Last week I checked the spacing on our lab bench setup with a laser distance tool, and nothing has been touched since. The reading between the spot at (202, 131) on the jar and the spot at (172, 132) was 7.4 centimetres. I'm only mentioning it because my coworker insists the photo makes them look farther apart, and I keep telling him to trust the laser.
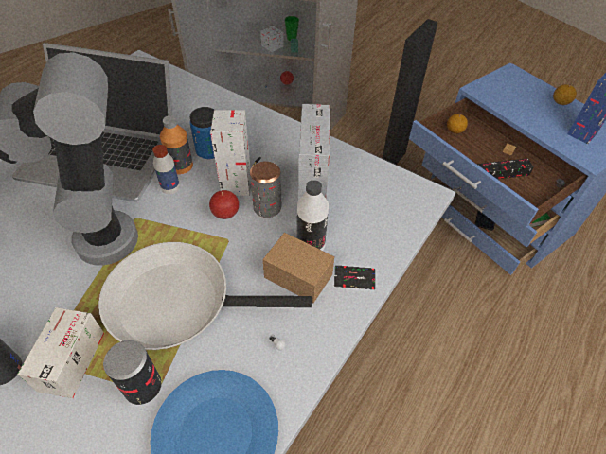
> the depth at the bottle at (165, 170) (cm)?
107.8 centimetres
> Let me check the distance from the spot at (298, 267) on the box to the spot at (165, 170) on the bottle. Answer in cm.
39.7 centimetres
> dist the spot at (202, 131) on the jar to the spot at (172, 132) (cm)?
7.4 centimetres
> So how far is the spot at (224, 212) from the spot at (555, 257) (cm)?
142 centimetres
